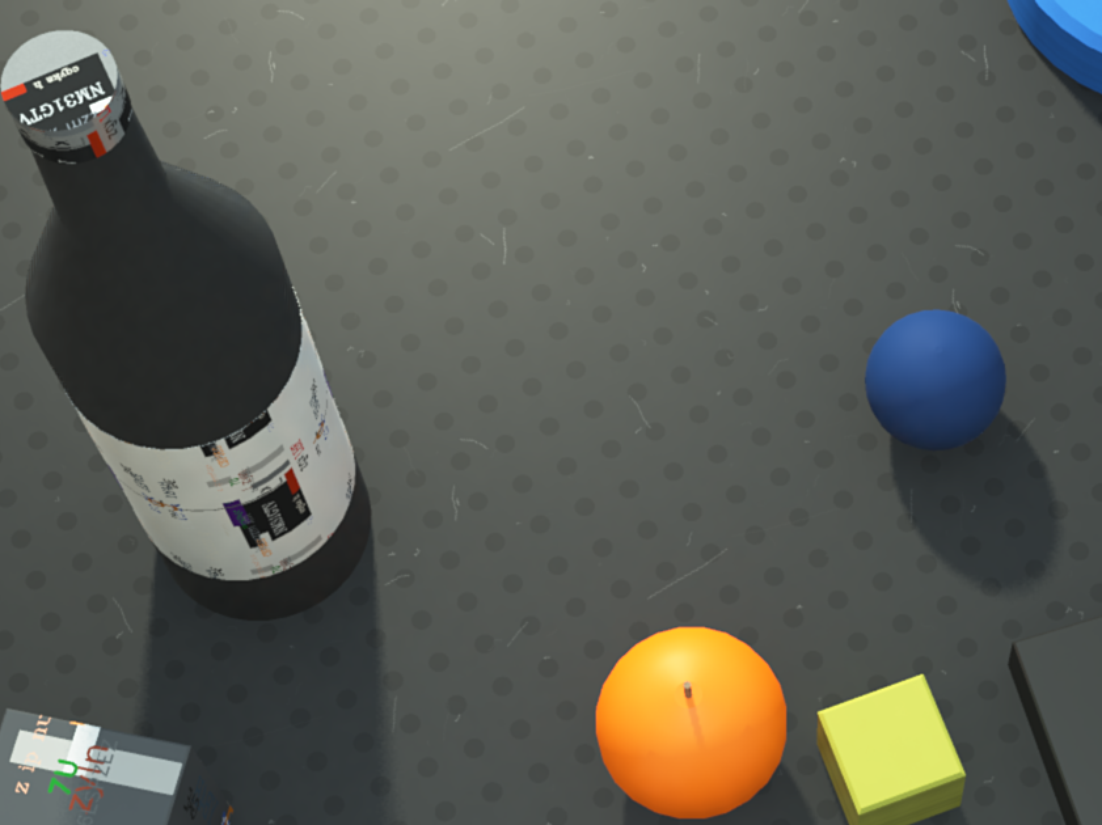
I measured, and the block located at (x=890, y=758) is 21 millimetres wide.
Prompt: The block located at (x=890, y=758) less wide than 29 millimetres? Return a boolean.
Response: True

